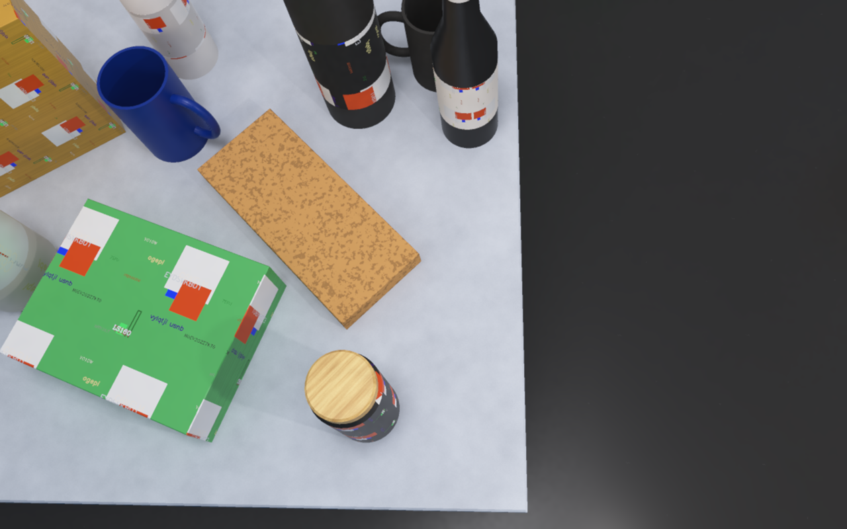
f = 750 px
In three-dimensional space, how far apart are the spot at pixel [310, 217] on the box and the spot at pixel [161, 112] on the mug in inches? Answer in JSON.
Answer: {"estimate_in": 7}
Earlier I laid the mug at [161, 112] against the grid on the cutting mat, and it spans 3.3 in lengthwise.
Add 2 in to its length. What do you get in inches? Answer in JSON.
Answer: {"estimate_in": 5.3}
